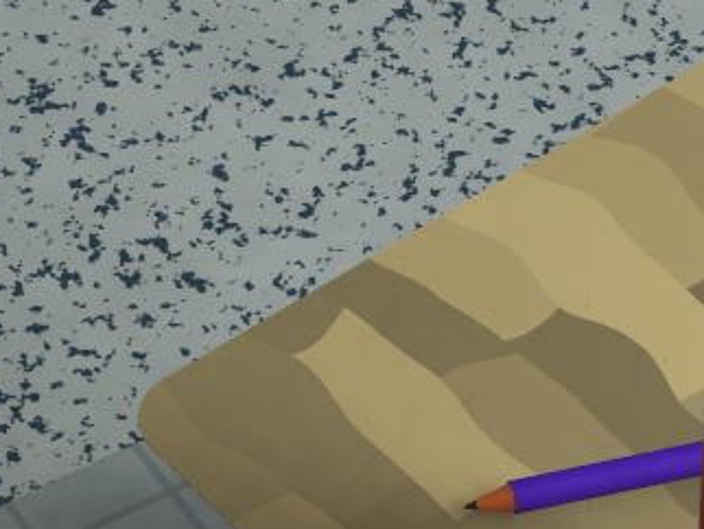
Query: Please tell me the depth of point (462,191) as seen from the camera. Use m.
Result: 2.51
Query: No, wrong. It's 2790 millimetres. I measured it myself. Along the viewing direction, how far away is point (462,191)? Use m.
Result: 2.79
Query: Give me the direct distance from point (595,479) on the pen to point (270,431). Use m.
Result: 0.1
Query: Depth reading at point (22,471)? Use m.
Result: 2.65
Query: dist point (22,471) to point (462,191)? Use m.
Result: 0.31
